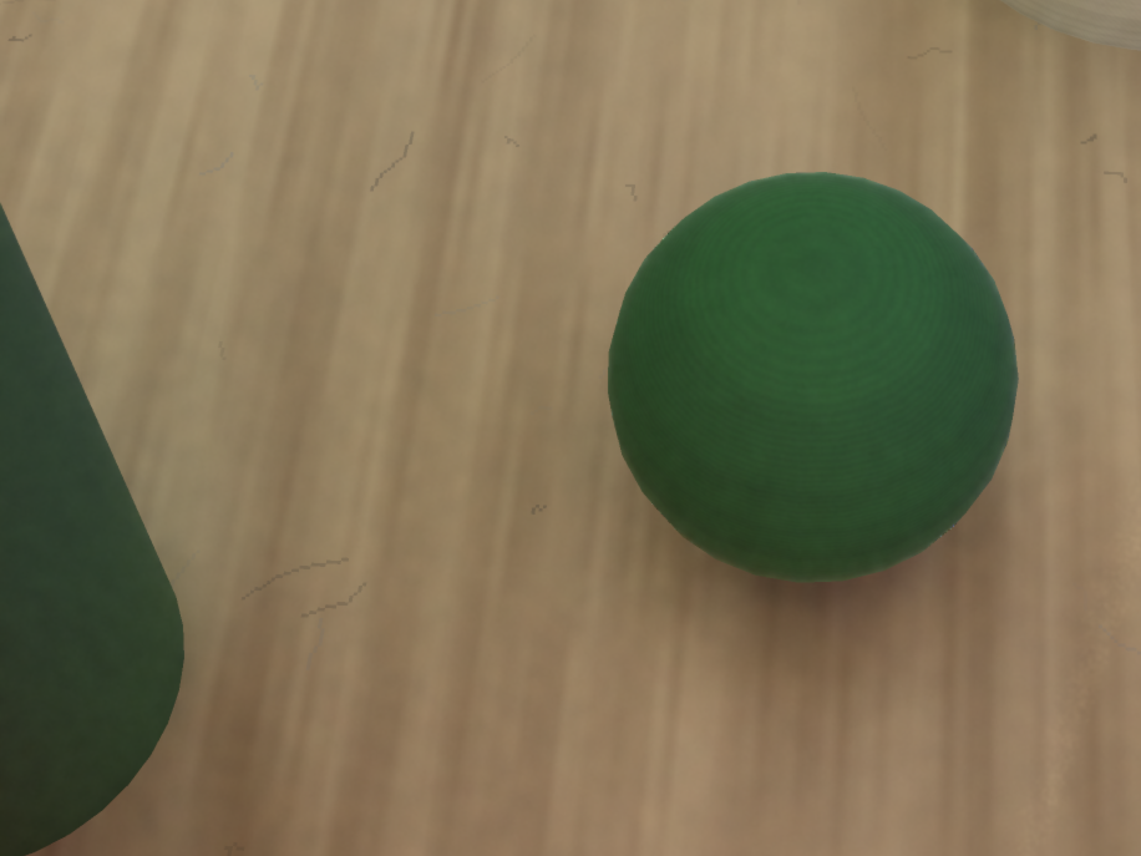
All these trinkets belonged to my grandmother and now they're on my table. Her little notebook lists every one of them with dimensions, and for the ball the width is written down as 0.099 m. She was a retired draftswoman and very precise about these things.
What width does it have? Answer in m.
0.099
